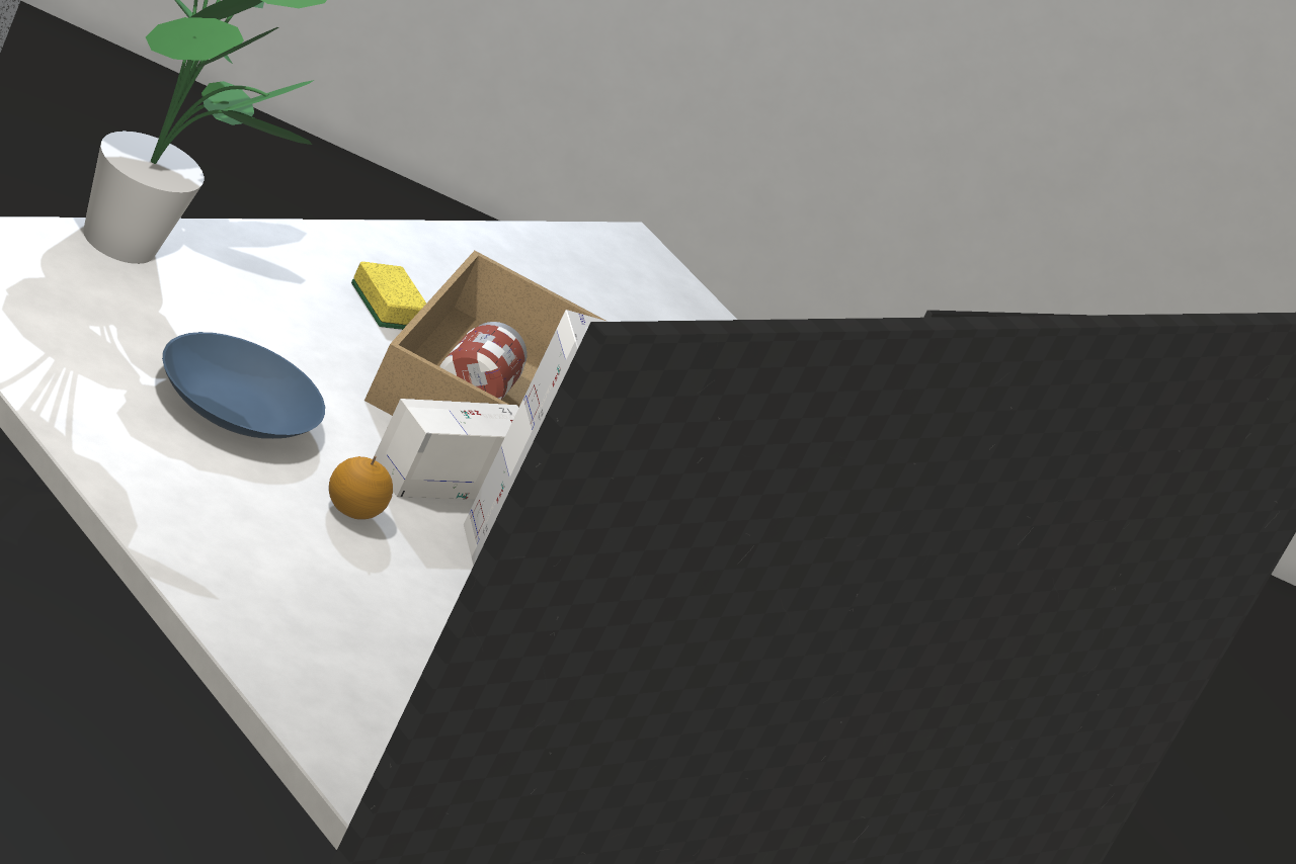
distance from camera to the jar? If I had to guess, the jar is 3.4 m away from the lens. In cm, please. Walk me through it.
Real span: about 7.6 cm
Opposite edges: (462, 339), (522, 372)
Apparent span = sqrt((522 - 462)^2 + (372 - 339)^2) = 68 px
Focal length: about 4290 px
Depth = focal length * real span / apparent span = 4290 * 7.6 / 68 = 479.5 cm
